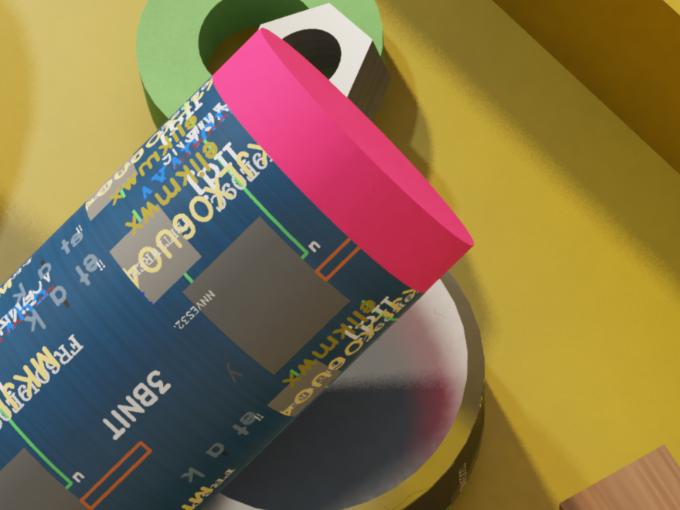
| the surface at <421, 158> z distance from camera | 67 cm |
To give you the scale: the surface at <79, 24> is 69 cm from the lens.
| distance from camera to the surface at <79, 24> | 69 cm |
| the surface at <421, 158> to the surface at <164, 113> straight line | 7 cm |
